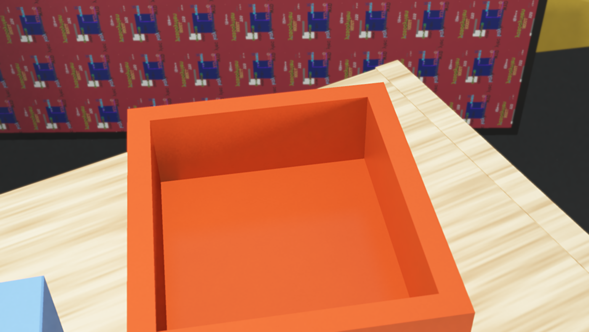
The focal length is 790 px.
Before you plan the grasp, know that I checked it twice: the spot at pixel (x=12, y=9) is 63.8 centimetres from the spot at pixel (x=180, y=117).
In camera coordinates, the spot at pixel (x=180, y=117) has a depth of 26.5 centimetres.
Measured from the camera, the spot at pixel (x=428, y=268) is 21.7 centimetres away.
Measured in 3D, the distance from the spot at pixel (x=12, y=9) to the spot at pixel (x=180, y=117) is 63.8 centimetres.
